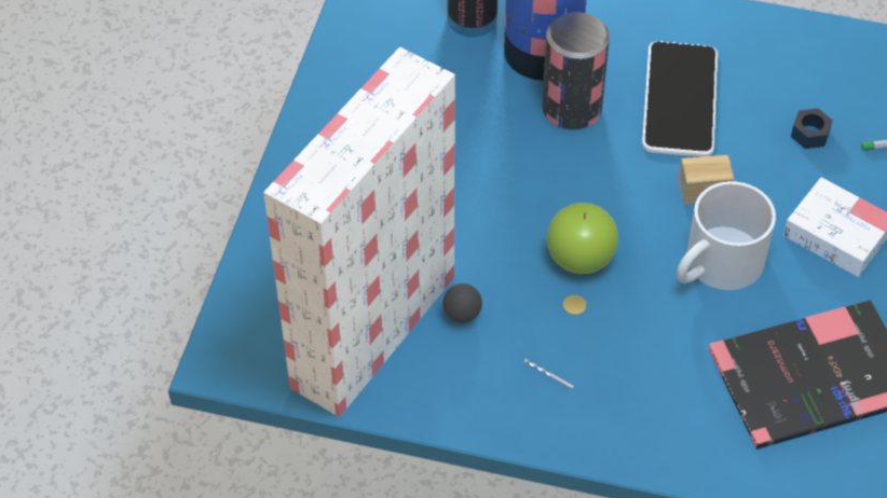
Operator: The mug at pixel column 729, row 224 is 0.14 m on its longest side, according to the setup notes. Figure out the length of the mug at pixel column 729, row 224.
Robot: 0.14 m
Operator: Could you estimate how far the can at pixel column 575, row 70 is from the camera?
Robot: 2.4 m
